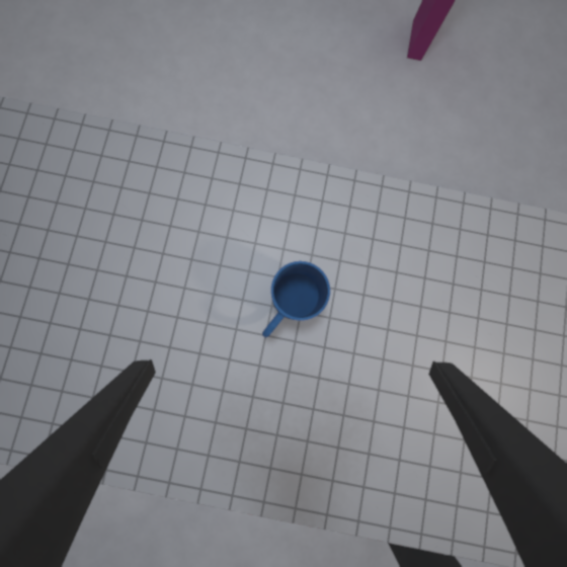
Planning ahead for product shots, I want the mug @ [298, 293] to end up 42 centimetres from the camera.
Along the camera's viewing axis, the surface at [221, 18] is 152.9 centimetres out.
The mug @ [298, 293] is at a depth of 40.8 centimetres.
